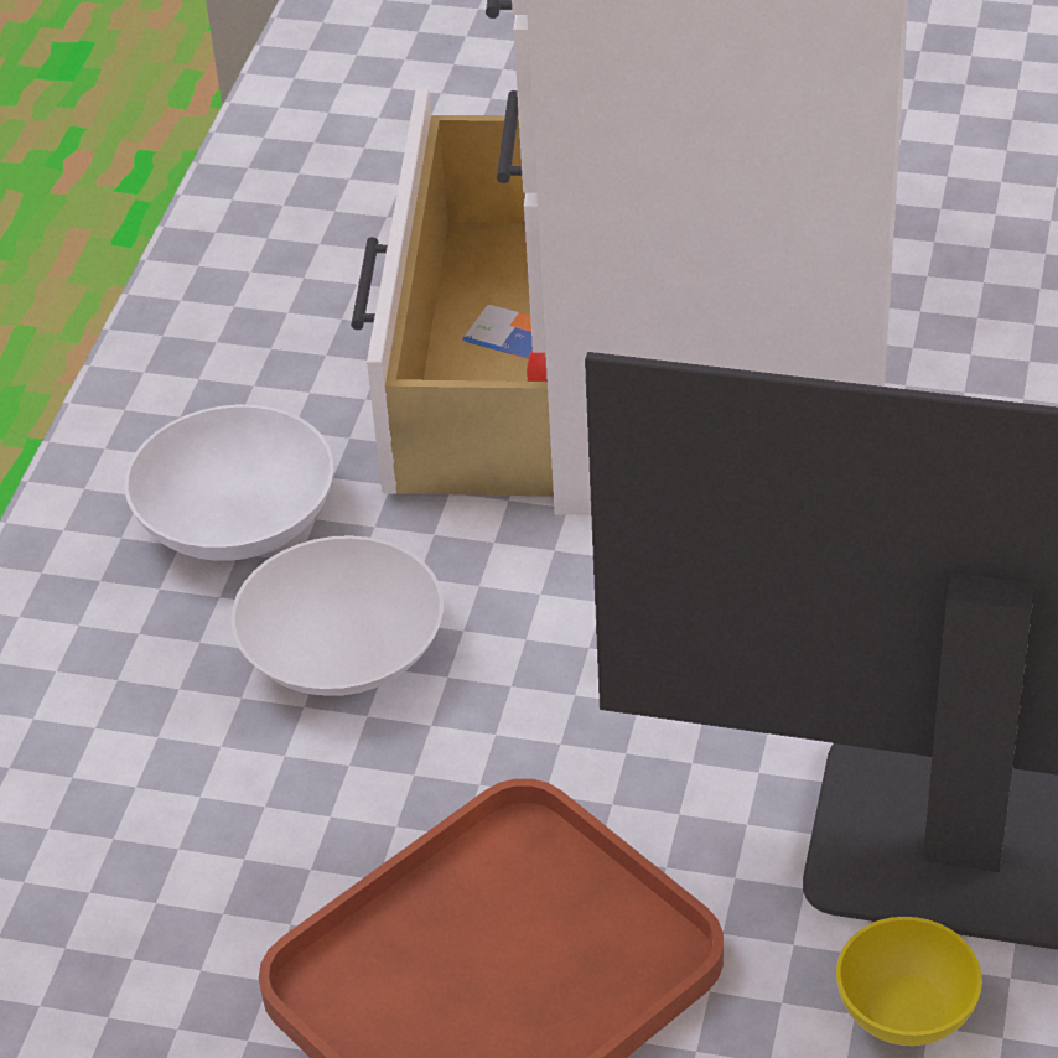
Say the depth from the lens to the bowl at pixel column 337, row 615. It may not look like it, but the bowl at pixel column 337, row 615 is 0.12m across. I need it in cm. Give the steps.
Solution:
Actual size = 12.0 cm (from the question)
Opposite edges: (232, 616), (441, 616)
Size in pixels = 441 - 232 = 209 px
Focal length ≈ 2660 px
Depth = focal length * actual size / size in pixels = 2660 * 12.0 / 209 = 152.7 cm
